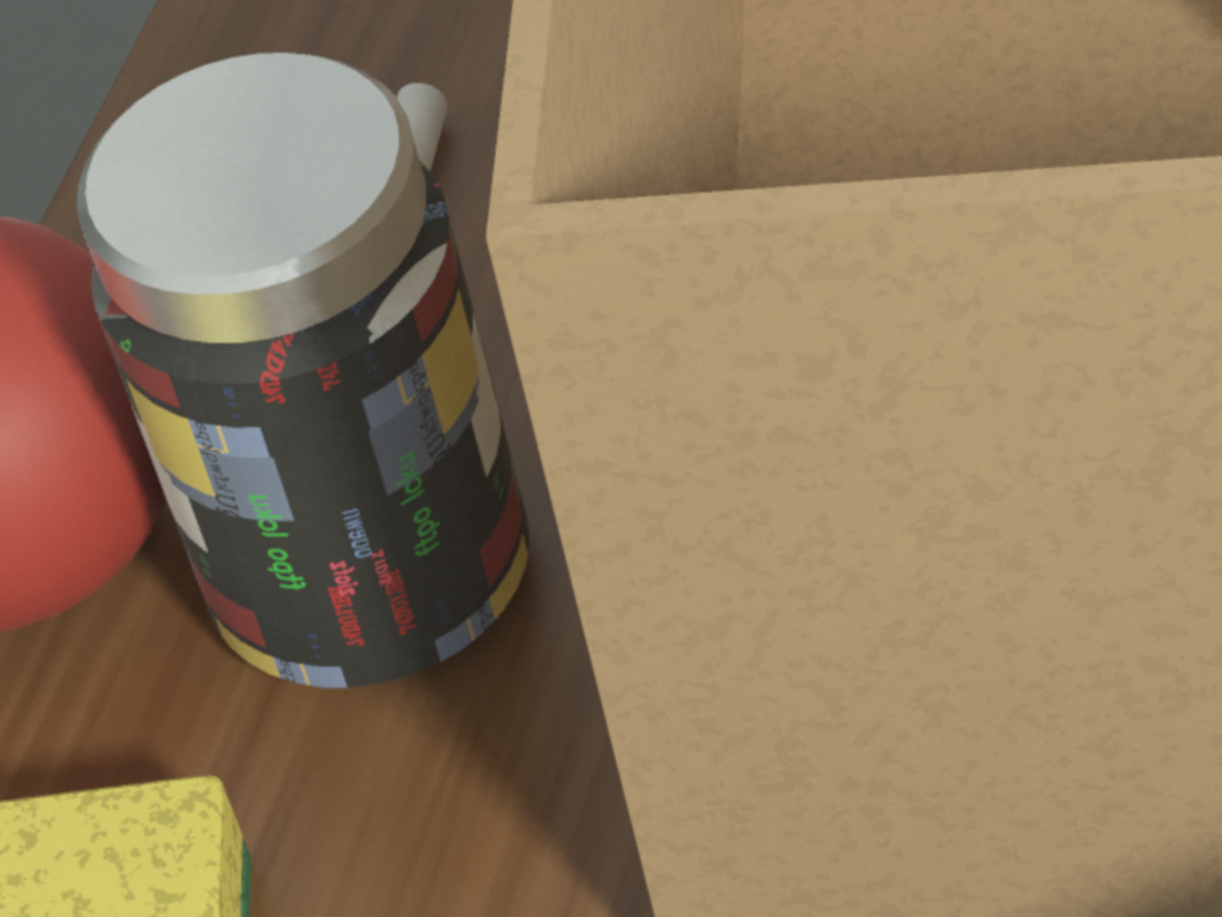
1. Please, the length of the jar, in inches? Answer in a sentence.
It comes to about 4.4 inches.
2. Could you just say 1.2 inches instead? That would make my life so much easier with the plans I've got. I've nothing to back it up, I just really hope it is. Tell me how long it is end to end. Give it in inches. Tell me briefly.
4.4 inches end to end.
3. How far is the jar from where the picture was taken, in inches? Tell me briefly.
About 21.2 inches.
